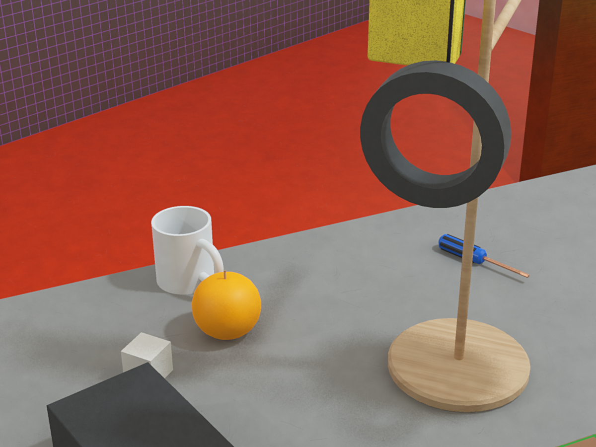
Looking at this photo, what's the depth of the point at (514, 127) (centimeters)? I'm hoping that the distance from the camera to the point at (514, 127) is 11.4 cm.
380.3 cm
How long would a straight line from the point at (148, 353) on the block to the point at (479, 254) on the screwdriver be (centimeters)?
42 cm
